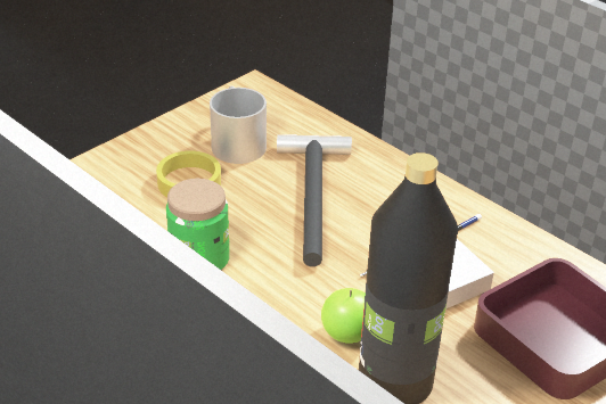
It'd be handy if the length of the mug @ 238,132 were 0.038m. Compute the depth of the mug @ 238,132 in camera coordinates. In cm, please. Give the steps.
Actual span ≈ 11.4 cm
Edges: (238, 88), (238, 163)
Apparent span = 163 - 88 = 75 px
Focal length ≈ 1030 px
Depth = focal length * actual span / apparent span = 1030 * 11.4 / 75 = 156.6 cm
